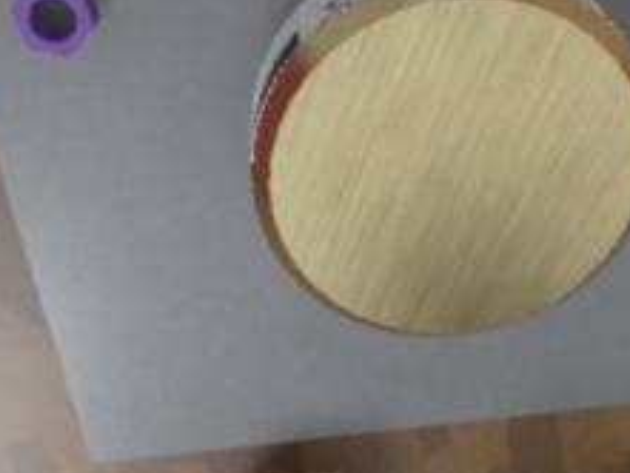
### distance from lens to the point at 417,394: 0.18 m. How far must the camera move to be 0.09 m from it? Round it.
0.09 m

